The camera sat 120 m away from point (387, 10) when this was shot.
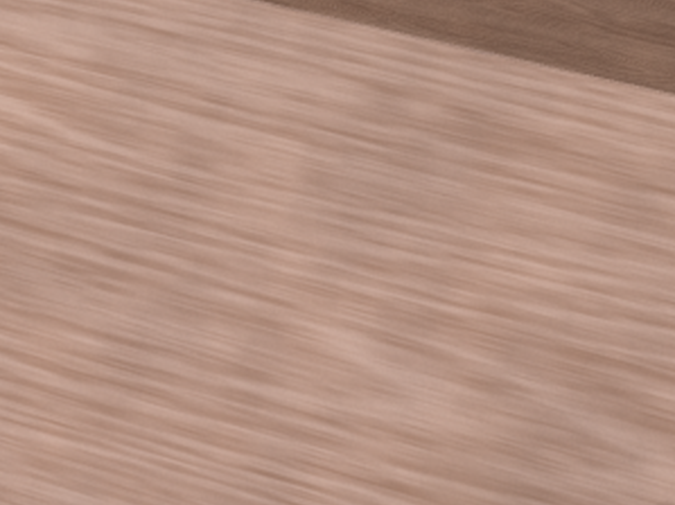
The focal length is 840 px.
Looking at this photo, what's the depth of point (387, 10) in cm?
About 118.4 centimetres, going by the photo. Is 120 m a typo?
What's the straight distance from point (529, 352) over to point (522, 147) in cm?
about 6.8 centimetres
